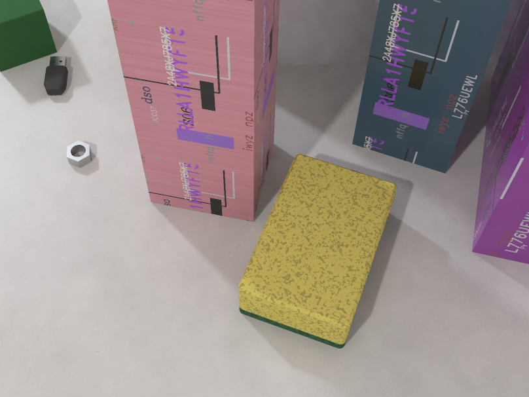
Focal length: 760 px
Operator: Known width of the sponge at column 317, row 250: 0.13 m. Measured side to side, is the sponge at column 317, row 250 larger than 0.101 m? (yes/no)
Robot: Yes
